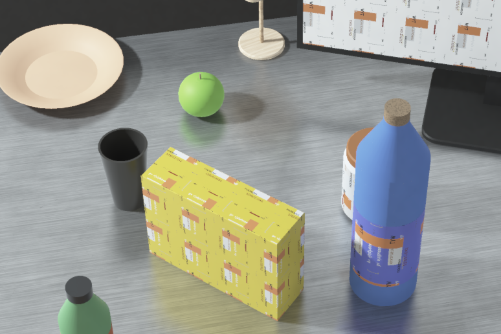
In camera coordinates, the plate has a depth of 6.3 feet.
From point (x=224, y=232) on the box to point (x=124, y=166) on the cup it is 0.6 feet.
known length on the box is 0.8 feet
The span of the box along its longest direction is 0.8 feet.
